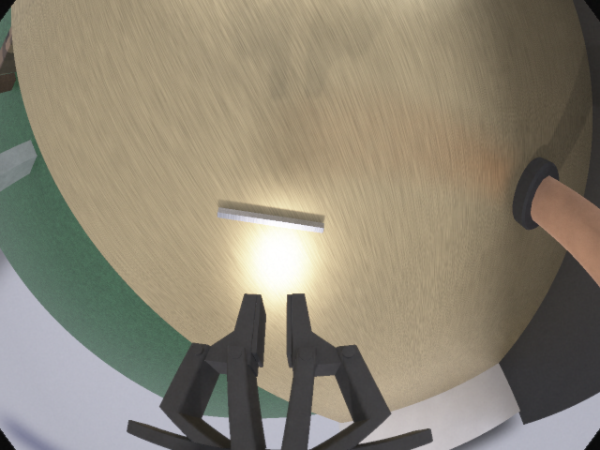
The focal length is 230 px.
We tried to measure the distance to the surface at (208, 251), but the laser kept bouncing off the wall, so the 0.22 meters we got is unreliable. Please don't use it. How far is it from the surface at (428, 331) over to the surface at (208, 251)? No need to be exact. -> approximately 0.34 meters
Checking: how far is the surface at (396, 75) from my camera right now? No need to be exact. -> approximately 0.12 meters
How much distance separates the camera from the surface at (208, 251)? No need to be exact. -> approximately 0.19 meters
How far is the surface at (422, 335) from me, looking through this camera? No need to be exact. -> approximately 0.3 meters
